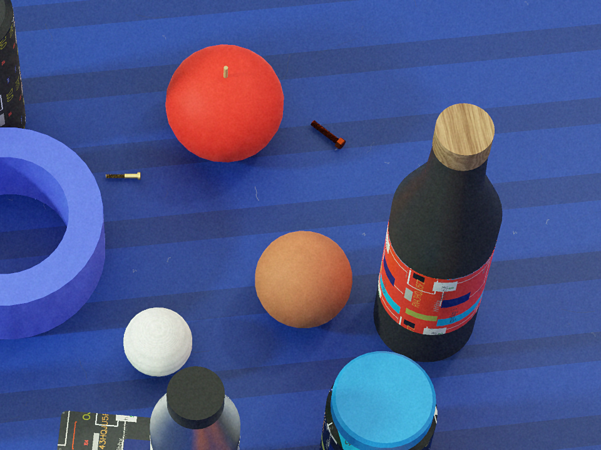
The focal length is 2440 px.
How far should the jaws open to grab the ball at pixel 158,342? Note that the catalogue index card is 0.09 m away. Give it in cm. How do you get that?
Depth ≈ 139.7 cm
Endpoints: (123, 341), (191, 341)
Span in pixels = 191 − 123 = 68 px
Actual span = depth × span in pixels ÷ focal length = 139.7 × 68 ÷ 2440 = 3.9 cm
